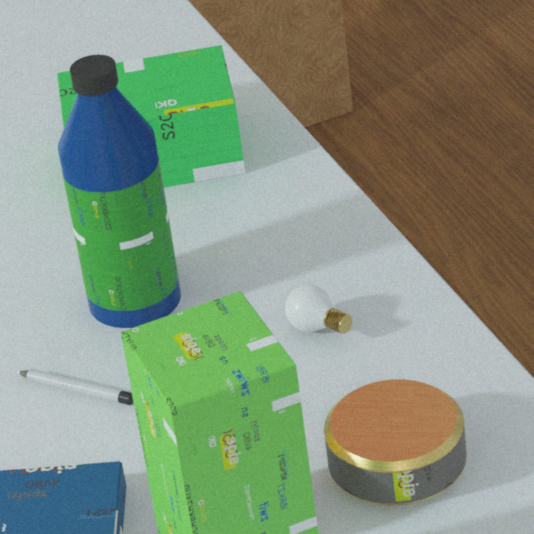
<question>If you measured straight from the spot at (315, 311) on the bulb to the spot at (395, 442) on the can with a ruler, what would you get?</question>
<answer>16 cm.</answer>
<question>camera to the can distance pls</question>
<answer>133 cm.</answer>
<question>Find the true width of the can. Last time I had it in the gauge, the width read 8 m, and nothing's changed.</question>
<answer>That 8 m doesn't fit this picture. I'd estimate 8 cm.</answer>
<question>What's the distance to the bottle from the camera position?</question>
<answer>145 cm.</answer>
